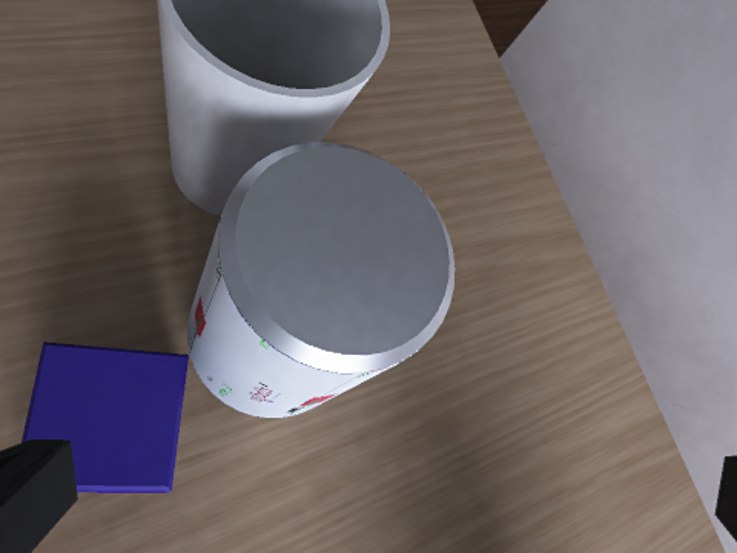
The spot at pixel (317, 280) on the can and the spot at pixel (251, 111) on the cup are 6 centimeters apart.
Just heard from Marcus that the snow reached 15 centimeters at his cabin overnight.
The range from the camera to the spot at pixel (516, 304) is 33 centimeters.
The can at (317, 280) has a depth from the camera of 17 centimeters.
